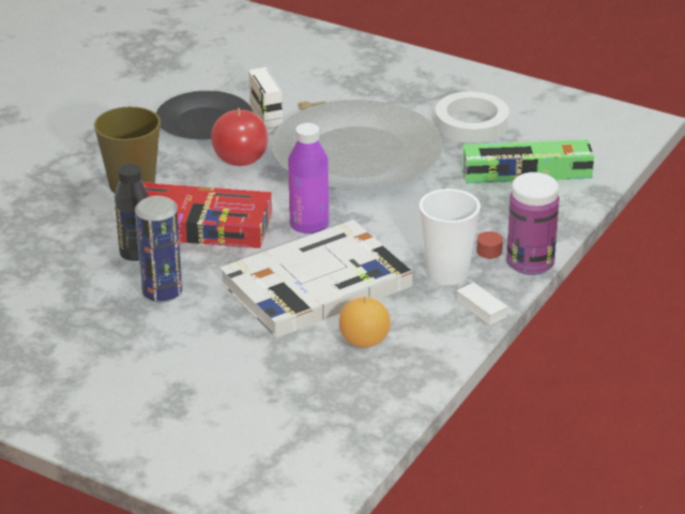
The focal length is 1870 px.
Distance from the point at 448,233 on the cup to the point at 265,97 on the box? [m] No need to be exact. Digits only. 0.5
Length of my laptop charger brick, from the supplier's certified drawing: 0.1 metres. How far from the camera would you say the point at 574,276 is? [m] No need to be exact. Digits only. 4
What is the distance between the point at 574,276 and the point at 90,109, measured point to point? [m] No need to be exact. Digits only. 1.5
